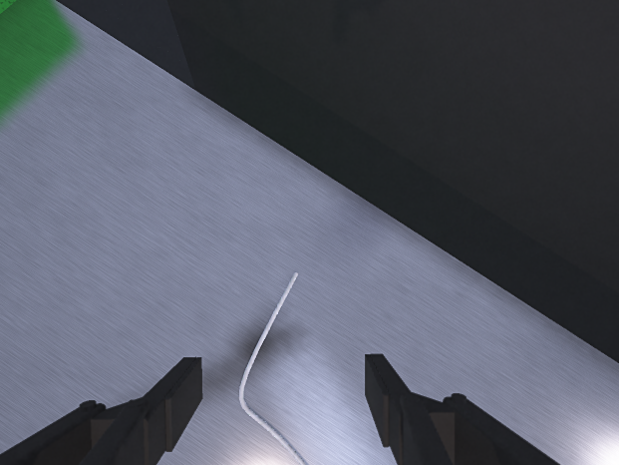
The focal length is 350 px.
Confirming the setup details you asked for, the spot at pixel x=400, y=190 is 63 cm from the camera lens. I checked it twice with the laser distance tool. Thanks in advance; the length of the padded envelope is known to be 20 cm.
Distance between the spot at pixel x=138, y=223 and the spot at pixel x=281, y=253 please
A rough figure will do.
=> The spot at pixel x=138, y=223 and the spot at pixel x=281, y=253 are 13 cm apart.
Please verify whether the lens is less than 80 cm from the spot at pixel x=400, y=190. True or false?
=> True
